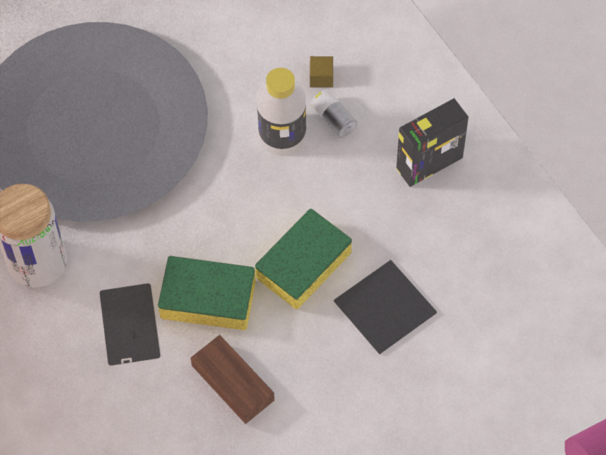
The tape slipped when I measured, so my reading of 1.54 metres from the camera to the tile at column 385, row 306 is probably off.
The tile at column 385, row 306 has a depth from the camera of 1.83 metres.
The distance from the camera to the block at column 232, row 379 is 1.78 metres.
